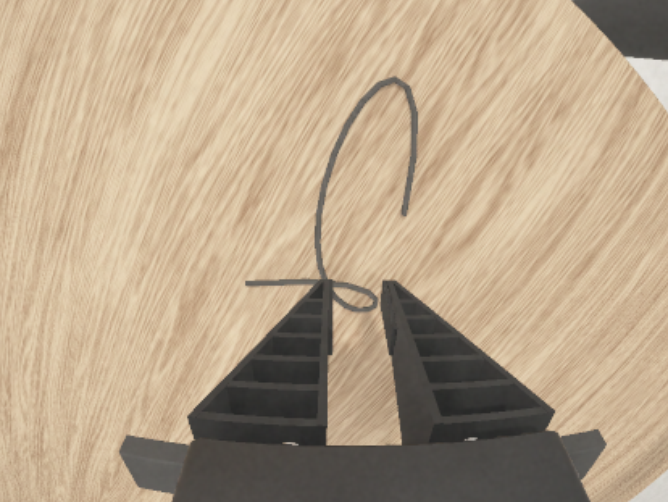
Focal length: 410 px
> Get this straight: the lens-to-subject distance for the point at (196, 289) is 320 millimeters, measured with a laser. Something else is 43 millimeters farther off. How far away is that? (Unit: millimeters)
363 millimeters
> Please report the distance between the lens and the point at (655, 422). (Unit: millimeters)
432 millimeters
